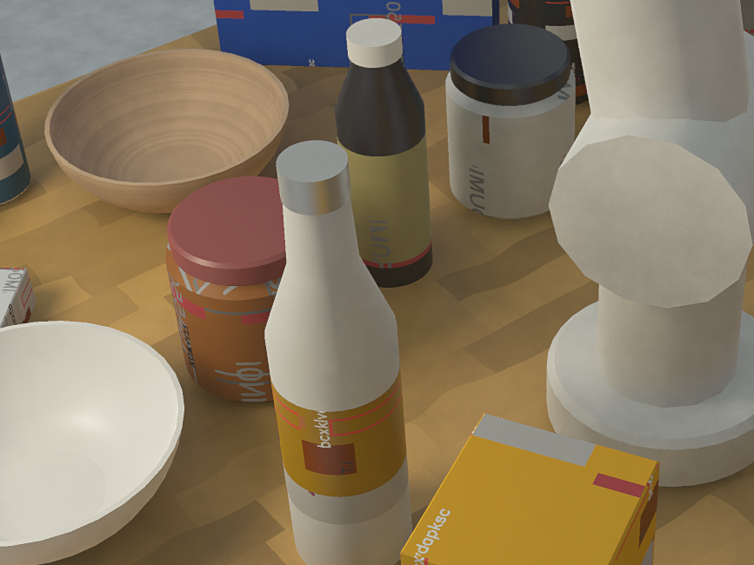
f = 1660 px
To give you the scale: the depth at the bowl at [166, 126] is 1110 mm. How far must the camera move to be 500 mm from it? 610 mm.
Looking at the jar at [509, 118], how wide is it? 77 mm.
